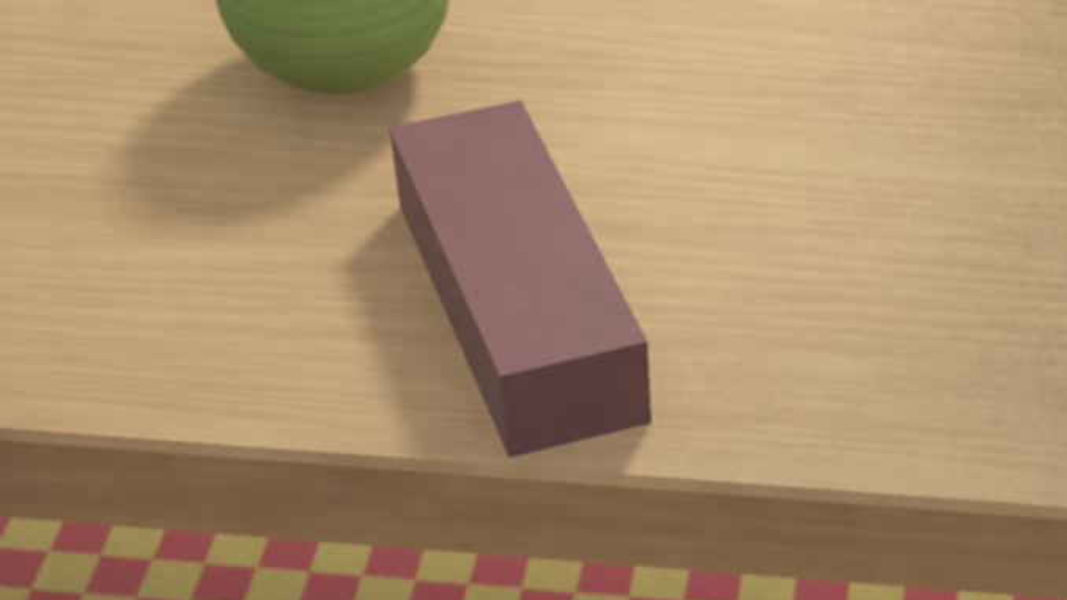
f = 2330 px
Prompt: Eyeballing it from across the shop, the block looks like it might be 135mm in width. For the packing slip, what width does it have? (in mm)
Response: 39mm.

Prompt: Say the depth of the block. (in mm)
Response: 539mm.

